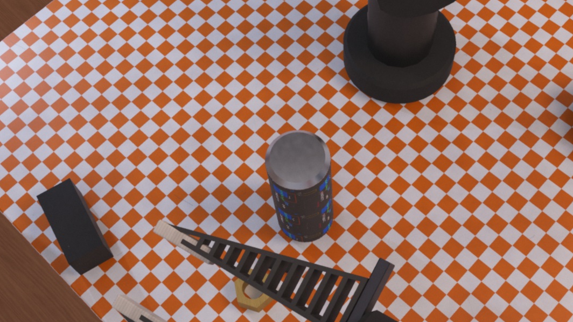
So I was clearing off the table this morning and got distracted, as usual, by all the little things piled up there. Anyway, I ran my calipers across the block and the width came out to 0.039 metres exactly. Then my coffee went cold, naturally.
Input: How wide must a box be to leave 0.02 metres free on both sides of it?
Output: Going by the figure you gave, it's 0.079 metres.
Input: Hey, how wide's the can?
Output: 0.052 metres wide.
